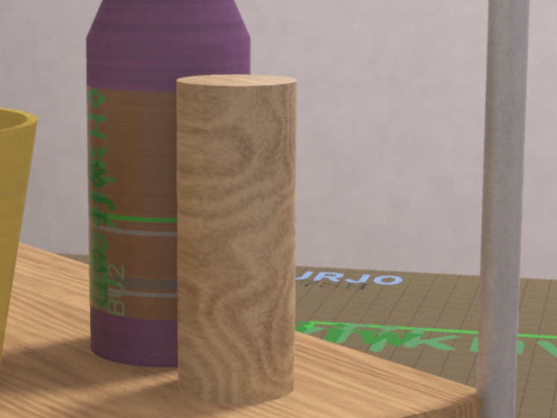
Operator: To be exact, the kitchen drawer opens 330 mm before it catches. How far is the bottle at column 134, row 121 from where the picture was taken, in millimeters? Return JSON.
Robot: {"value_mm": 477}
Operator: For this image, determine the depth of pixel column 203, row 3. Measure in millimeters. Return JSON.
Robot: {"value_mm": 479}
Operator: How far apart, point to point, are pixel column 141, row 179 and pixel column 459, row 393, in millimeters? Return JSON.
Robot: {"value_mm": 113}
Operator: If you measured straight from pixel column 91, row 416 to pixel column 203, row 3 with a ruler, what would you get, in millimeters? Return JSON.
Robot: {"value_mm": 128}
